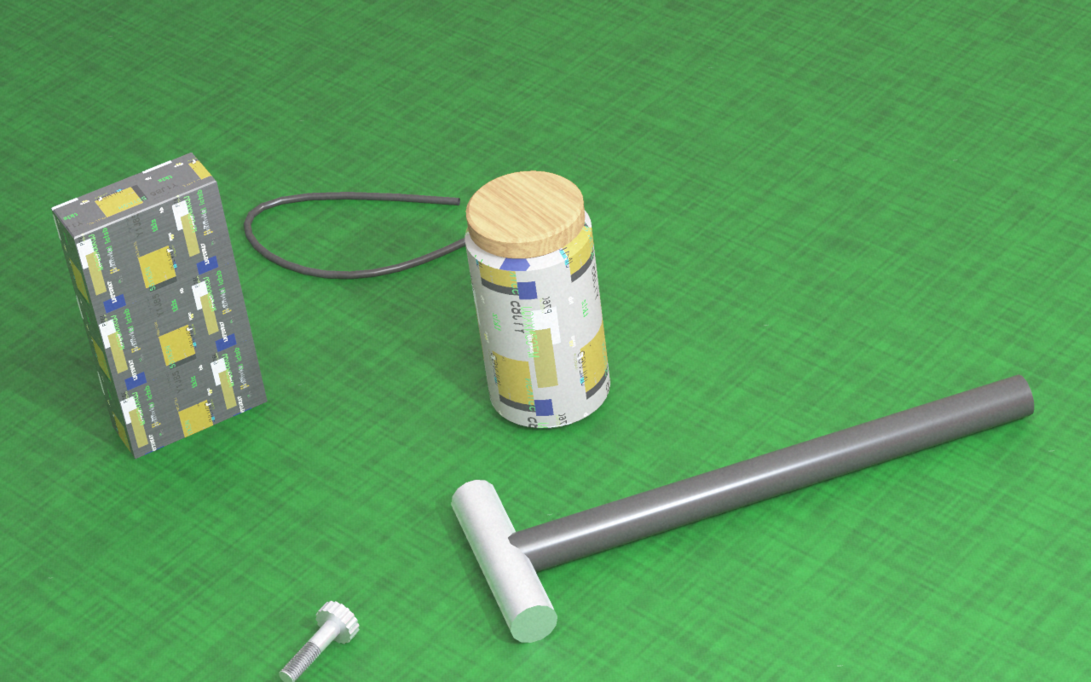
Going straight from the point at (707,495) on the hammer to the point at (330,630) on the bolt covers 0.7 ft.
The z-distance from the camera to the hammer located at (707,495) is 4.8 ft.
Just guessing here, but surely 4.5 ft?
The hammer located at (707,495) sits 4.8 ft from the camera.
